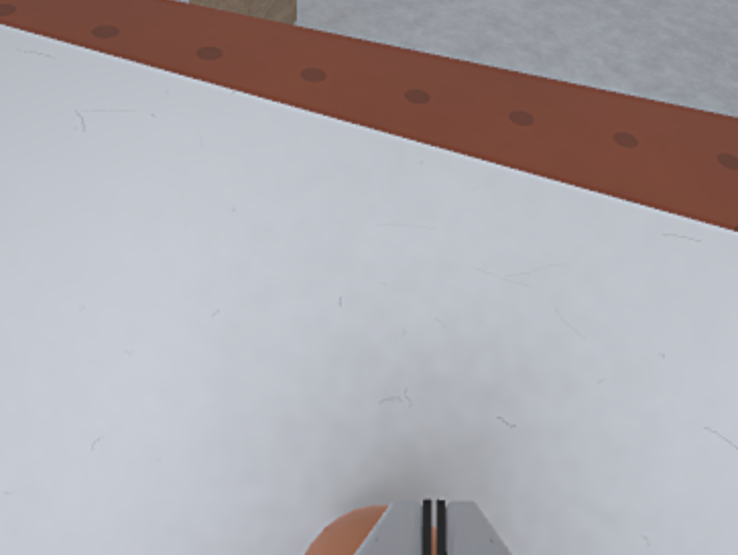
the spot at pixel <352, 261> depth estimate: 9.8 inches
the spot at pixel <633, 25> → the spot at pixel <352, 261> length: 76.4 inches
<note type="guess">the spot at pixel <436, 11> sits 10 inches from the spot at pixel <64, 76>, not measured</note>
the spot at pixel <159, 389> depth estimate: 8.2 inches
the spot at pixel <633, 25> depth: 73.3 inches
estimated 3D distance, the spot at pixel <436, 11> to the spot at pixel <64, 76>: 65.5 inches
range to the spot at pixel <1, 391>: 8 inches
